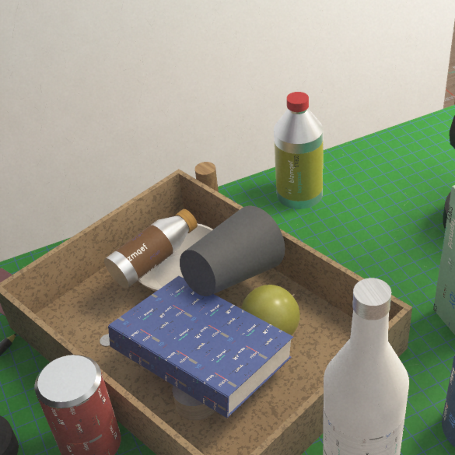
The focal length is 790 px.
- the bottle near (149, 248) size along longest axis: 12.9 cm
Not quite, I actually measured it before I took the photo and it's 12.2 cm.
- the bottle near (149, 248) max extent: 12.2 cm
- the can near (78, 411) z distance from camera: 73.8 cm
